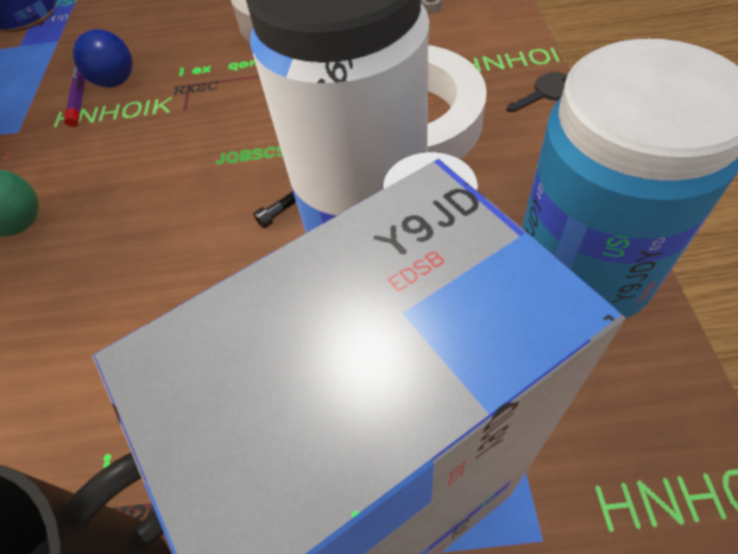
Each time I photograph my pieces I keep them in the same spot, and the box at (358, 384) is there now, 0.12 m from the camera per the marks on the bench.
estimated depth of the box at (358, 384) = 0.12 m
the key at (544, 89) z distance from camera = 0.476 m
